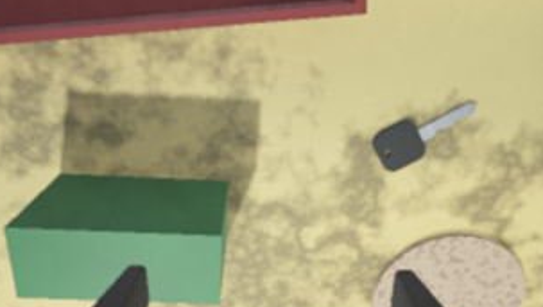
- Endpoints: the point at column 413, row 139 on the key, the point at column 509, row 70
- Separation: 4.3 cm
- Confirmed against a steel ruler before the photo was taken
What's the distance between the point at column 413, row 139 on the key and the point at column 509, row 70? 4.3 cm
